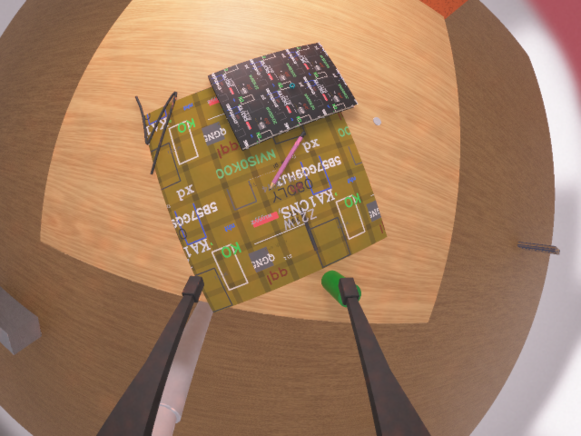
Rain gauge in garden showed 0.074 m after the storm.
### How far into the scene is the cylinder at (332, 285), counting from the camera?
It's 0.363 m away.

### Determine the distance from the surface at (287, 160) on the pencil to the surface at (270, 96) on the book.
It comes to 0.125 m.

